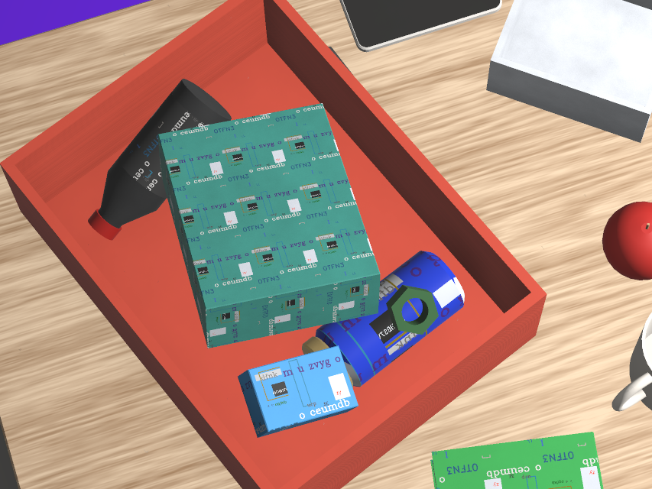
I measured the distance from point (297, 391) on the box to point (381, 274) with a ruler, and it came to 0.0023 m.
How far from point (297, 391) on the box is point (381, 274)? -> About 0.19 m, going by the photo. Is 0.0023 m a typo?
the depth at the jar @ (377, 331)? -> 1.81 m
